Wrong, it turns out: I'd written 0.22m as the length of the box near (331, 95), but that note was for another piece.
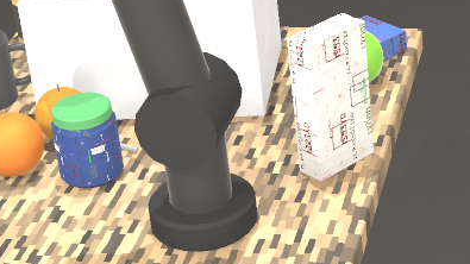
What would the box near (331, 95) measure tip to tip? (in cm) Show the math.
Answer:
Distance ~ 161.5 cm
Endpoints: (324, 22), (339, 170)
Apparent size = sqrt((339 - 324)**2 + (170 - 22)**2) = 149 px
Focal length ~ 1390 px
Physical size = distance * apparent size / focal length = 161.5 * 149 / 1390 = 17.3 cm
